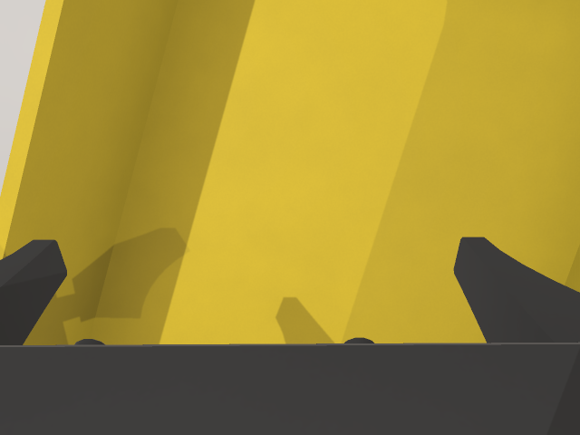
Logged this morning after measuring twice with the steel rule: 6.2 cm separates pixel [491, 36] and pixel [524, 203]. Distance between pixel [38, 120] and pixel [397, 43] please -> 12.3 cm
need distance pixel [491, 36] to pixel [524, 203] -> According to the information above, 6.2 cm.
